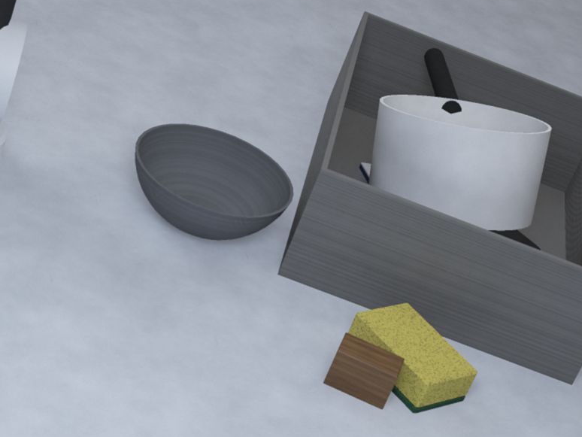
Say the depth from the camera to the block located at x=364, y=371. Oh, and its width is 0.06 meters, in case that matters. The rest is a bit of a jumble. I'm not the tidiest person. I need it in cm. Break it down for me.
Actual size = 6.0 cm (your figure)
Edge pixels: (334, 357), (394, 384)
Size in the image = sqrt((394 - 334)^2 + (384 - 357)^2) = 66 px
Focal length ≈ 1660 px
Depth = focal length * actual size / size in the image = 1660 * 6.0 / 66 = 150.9 cm
